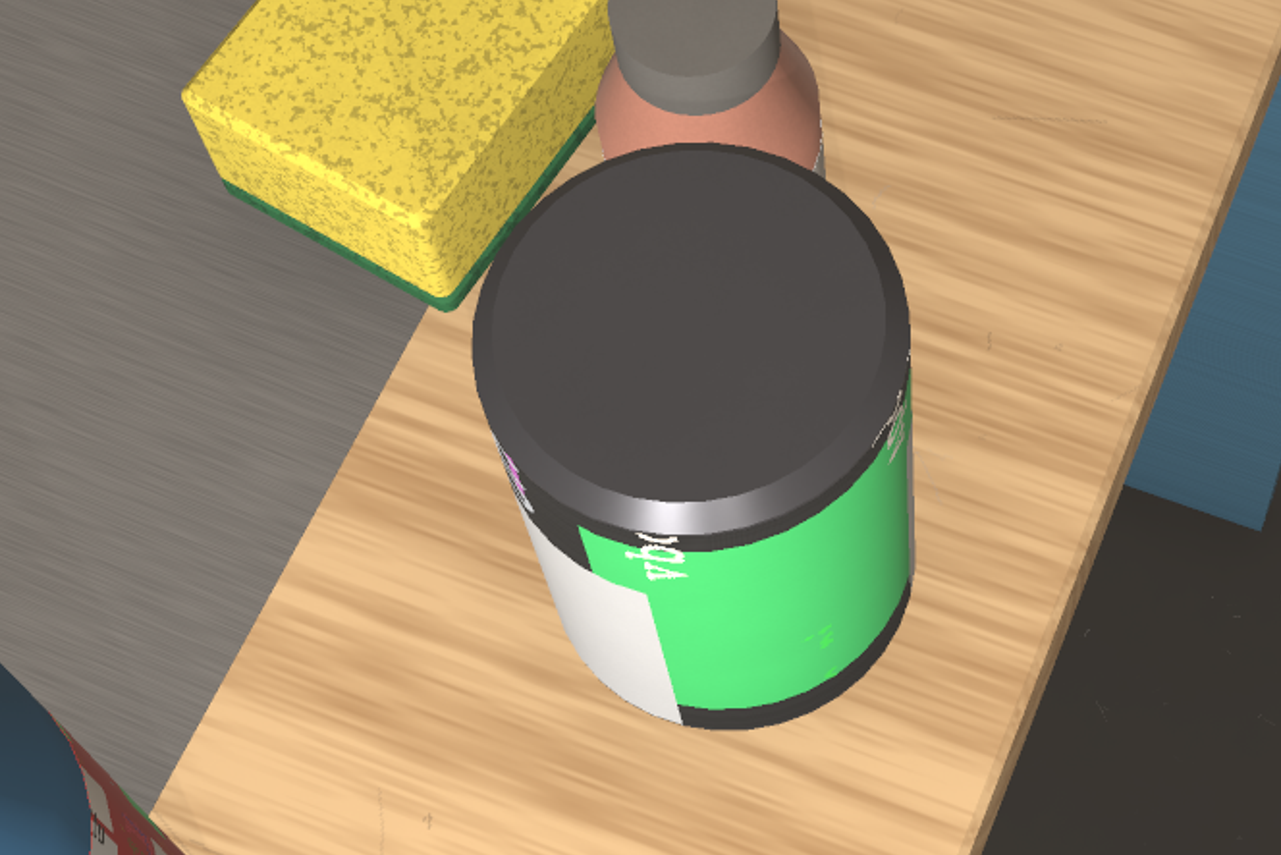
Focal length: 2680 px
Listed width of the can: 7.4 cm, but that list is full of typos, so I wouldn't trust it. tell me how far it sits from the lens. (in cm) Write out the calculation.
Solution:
Actual span ~ 7.0 cm
Edge pixels: (520, 505), (909, 362)
Apparent span = sqrt((909 - 520)**2 + (505 - 362)**2) = 414 px
Distance = focal length * actual span / apparent span = 2680 * 7.0 / 414 = 45.3 cm
